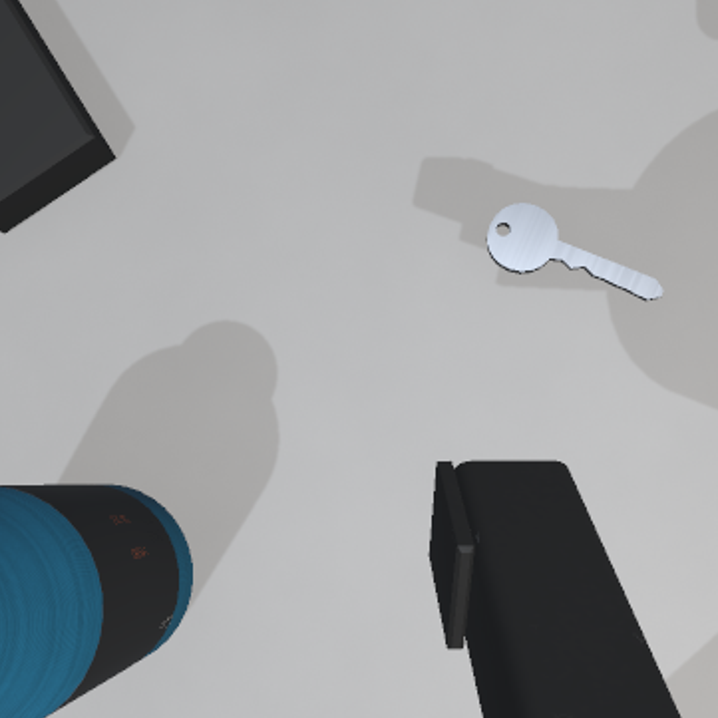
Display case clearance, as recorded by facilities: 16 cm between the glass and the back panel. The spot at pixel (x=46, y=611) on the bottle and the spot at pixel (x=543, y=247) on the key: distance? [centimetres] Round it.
17 cm.

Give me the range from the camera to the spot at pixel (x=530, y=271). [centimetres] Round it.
27 cm.

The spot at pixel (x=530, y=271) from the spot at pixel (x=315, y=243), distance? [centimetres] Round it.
6 cm.

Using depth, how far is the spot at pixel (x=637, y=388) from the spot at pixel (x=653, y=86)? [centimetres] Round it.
9 cm.

